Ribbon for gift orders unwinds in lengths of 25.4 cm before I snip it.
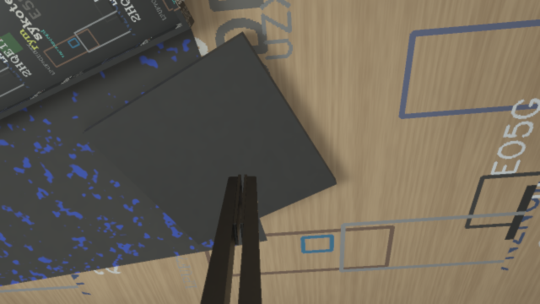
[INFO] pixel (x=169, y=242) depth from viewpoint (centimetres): 24.5
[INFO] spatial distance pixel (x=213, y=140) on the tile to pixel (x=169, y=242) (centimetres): 9.5
